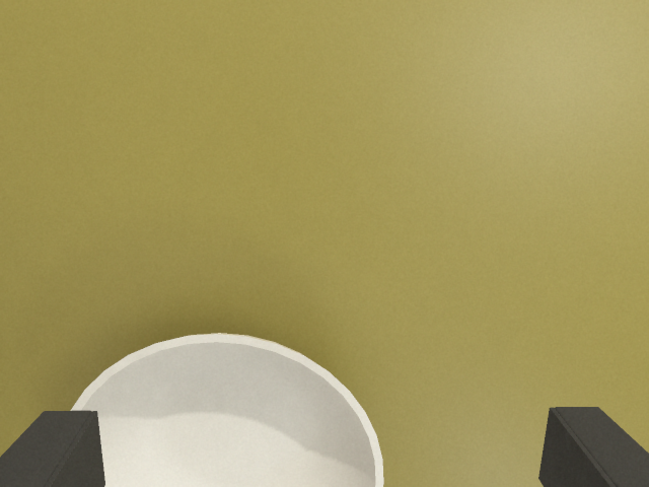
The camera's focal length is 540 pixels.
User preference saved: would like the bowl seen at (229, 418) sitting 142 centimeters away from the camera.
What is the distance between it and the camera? about 22.7 centimeters
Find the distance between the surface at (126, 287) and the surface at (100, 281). about 1 centimeter
